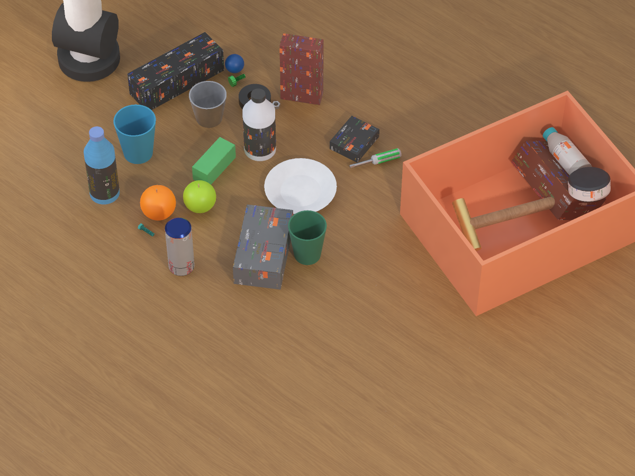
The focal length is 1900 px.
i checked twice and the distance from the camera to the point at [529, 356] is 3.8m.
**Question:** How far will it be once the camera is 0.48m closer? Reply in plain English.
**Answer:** That would be 3.32m.

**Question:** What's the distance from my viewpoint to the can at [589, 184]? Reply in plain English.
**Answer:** 3.87m.

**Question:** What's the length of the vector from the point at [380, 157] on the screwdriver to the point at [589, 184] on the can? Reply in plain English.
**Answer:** Straight line: 0.47m.

